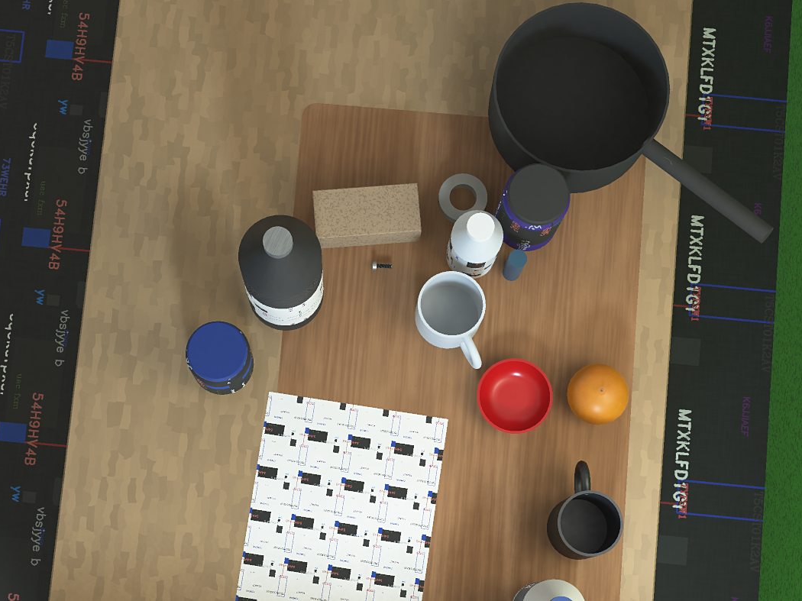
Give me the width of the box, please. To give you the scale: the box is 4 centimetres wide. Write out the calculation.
True size = 4.0 cm (your figure)
There's nothing to calculate: the width is 4.0 cm.
